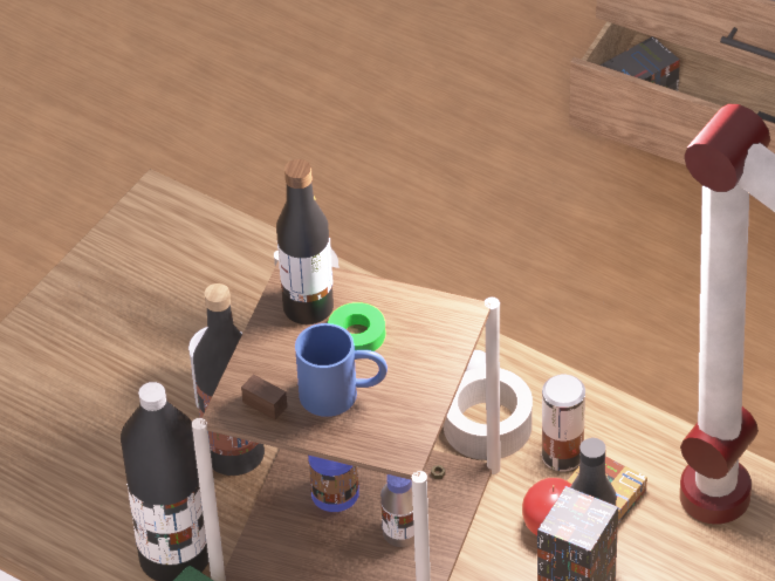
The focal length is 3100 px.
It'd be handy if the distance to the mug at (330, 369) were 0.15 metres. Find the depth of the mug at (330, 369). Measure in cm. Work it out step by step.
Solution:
True span: about 9.5 cm
Edges: (297, 337), (356, 395)
Span in pixels = sqrt((356 - 297)^2 + (395 - 337)^2) = 83 px
Depth = focal length * true span / span in pixels = 3100 * 9.5 / 83 = 354.8 cm
